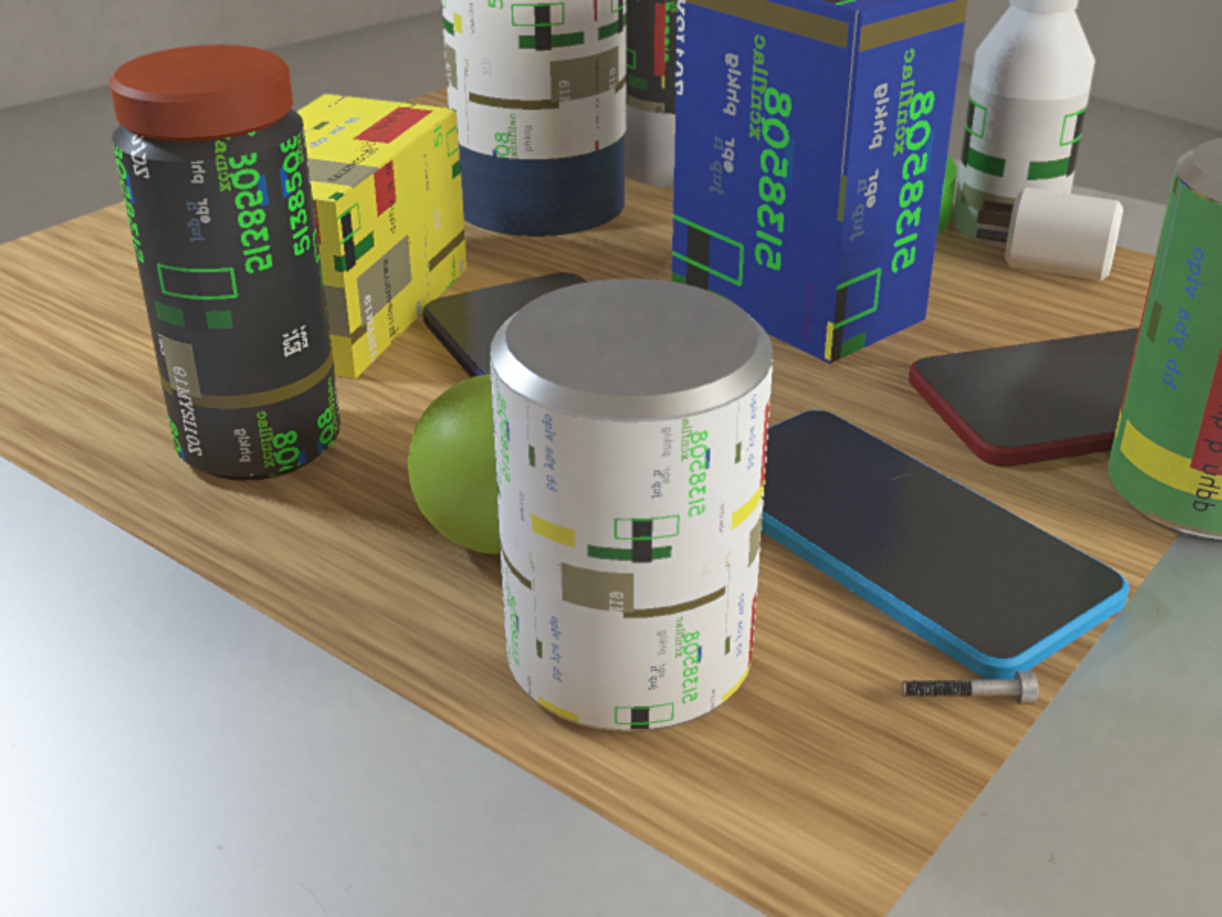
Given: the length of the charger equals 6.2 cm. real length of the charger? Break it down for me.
Actual size ≈ 6.2 cm, as given
There's nothing to calculate: the length is 6.2 cm.
